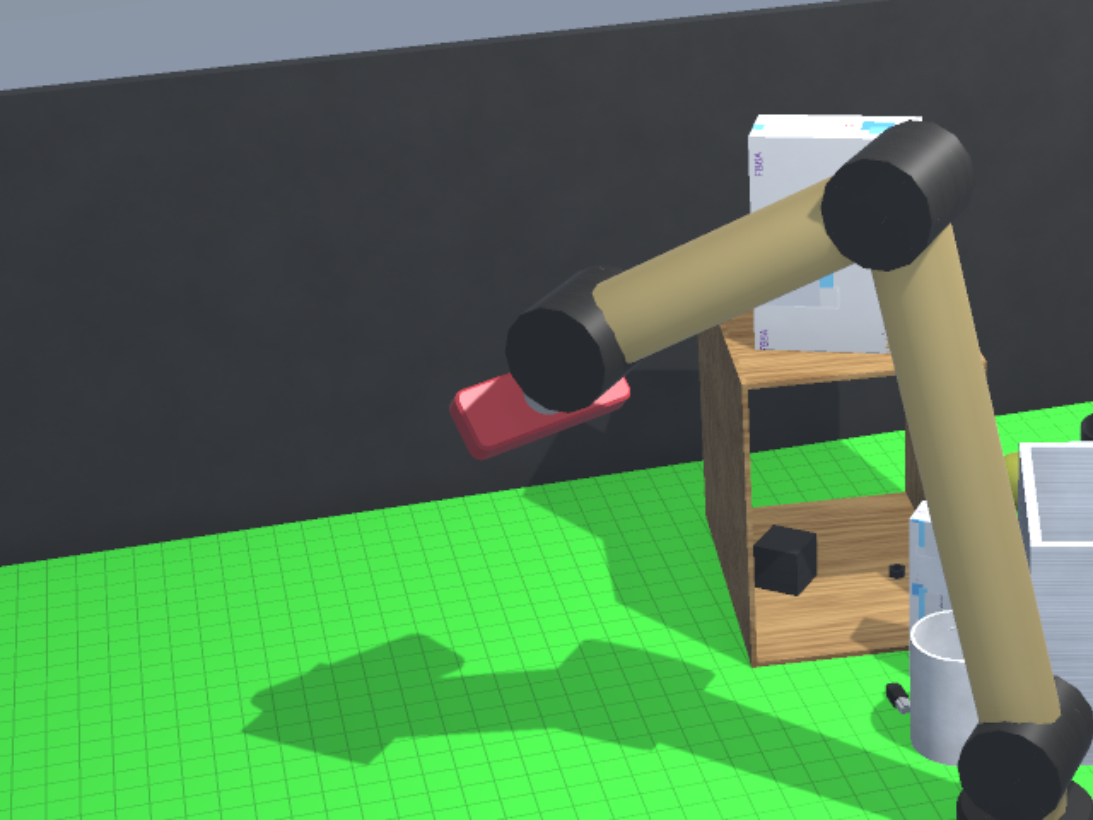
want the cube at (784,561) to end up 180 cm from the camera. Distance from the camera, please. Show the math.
Actual span ≈ 6.7 cm
Endpoints: (754, 554), (817, 566)
Span in the image = √((817 - 754)² + (566 - 554)²) = 64 px
Focal length ≈ 2280 px
Depth = focal length × actual span / span in the image = 2280 × 6.7 / 64 = 238.7 cm
